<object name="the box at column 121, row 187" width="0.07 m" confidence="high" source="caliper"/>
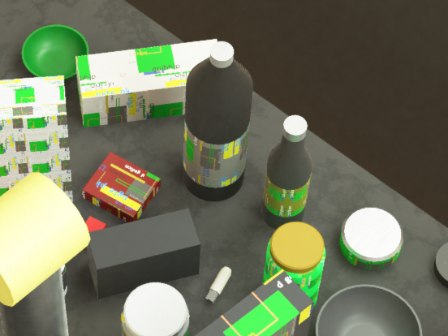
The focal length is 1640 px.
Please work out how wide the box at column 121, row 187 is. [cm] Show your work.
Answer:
Actual size ≈ 7.0 cm, as given
So the width is 7.0 cm.
